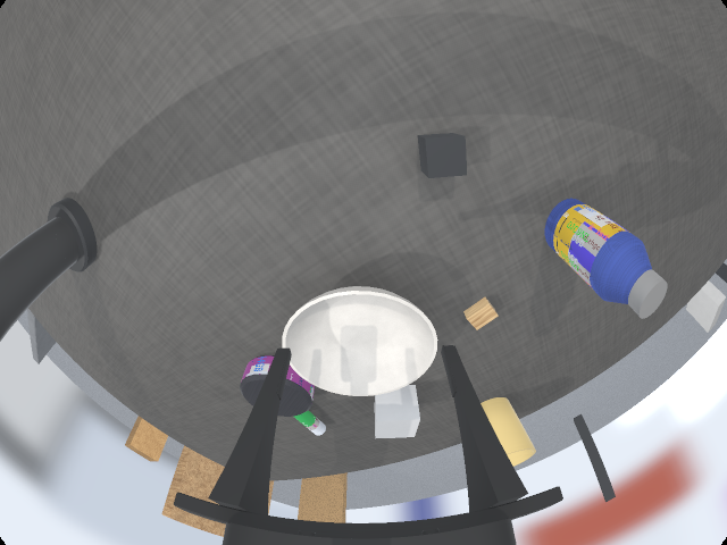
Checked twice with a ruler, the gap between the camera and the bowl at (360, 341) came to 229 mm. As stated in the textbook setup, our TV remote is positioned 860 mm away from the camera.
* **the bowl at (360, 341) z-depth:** 229 mm
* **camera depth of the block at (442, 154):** 133 mm
